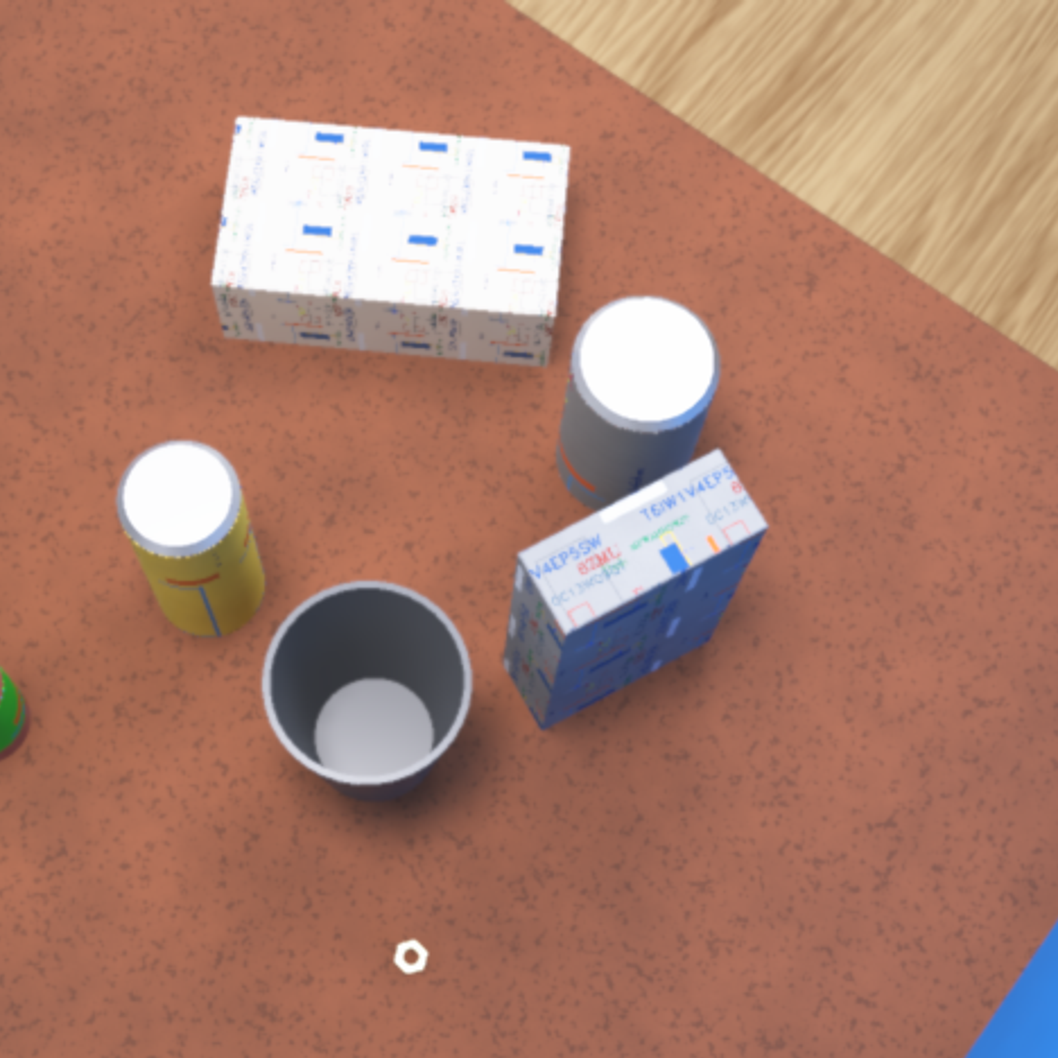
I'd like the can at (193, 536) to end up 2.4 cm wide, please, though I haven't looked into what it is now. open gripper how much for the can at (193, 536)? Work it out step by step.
Distance from the camera ≈ 80.9 cm
Edge pixels: (140, 556), (247, 521)
Size in pixels = sqrt((247 - 140)^2 + (556 - 521)^2) = 113 px
Focal length ≈ 1890 px
Real size = distance from the camera * size in pixels / focal length = 80.9 * 113 / 1890 = 4.8 cm
